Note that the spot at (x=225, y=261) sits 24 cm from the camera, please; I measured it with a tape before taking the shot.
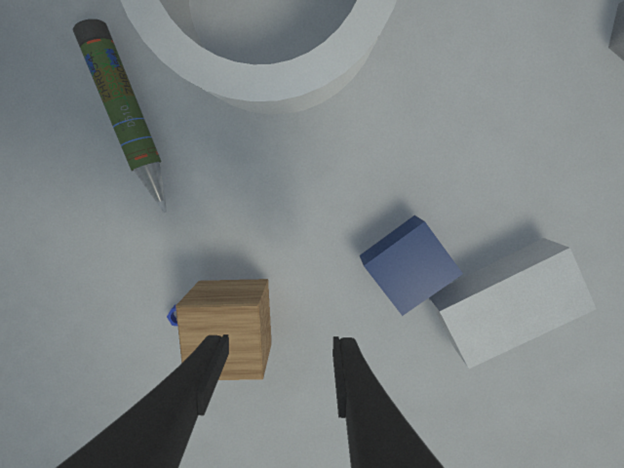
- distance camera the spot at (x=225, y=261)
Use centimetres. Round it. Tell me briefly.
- The camera is separated from the spot at (x=225, y=261) by 24 cm.
